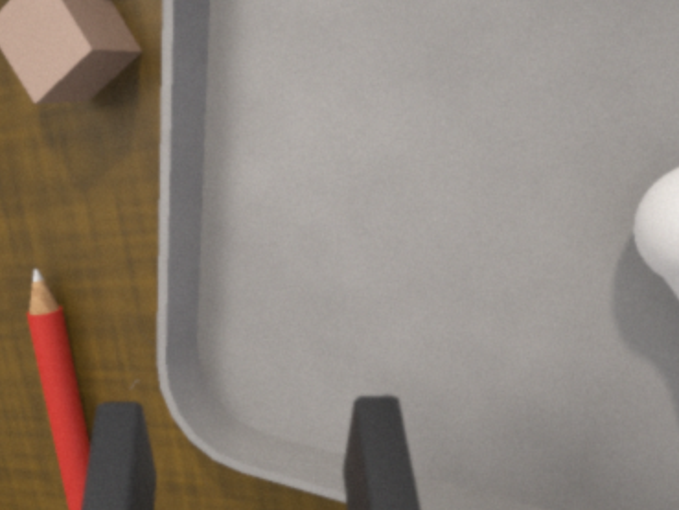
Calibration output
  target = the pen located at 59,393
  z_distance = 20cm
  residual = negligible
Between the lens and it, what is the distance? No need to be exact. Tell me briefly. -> That's 20cm.
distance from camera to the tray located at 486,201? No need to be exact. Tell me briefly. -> 16cm from the camera.
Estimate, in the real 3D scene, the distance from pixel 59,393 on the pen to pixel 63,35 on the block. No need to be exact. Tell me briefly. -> 10cm
